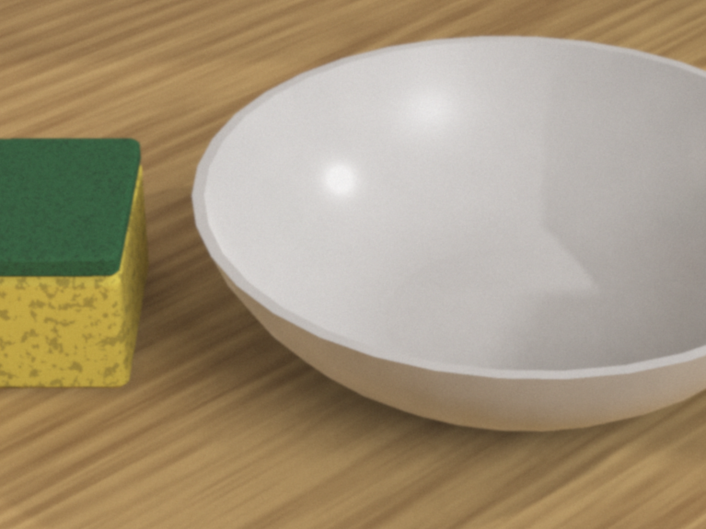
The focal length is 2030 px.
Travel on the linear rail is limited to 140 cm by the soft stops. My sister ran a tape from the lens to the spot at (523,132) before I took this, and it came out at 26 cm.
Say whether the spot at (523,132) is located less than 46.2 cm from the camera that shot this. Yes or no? Yes.
